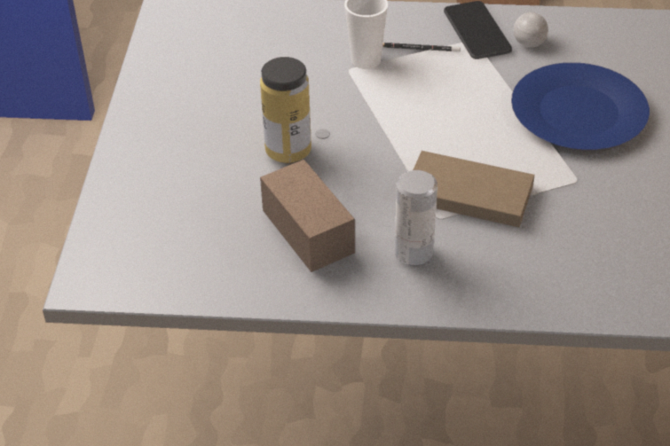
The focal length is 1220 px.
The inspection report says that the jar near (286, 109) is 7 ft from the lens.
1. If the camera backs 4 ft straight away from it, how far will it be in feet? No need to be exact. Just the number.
11
